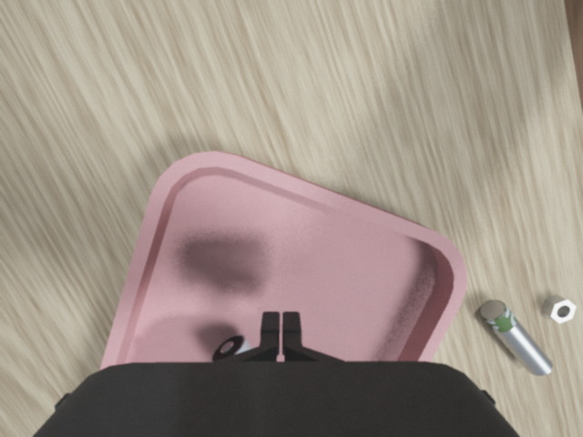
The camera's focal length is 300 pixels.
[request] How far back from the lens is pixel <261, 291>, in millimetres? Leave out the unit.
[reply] 165
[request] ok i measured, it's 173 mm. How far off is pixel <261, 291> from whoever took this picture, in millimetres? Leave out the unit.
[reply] 173
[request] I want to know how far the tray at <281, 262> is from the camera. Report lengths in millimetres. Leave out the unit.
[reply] 170
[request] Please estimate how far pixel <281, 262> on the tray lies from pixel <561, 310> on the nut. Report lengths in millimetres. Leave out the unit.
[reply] 177
